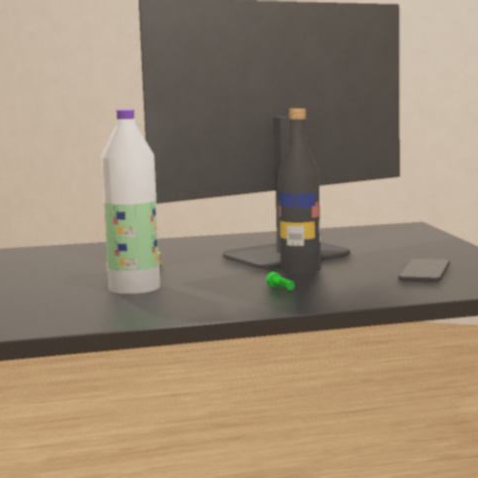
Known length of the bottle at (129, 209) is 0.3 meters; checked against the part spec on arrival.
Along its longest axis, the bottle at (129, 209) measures 0.3 meters.
